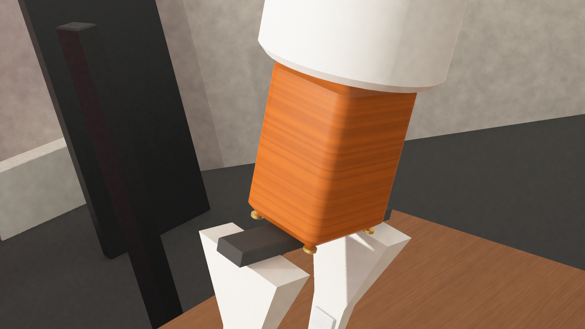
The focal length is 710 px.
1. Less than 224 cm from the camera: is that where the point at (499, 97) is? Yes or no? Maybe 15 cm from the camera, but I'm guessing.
no
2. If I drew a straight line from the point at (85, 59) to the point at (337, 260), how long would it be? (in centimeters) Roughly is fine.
127 cm
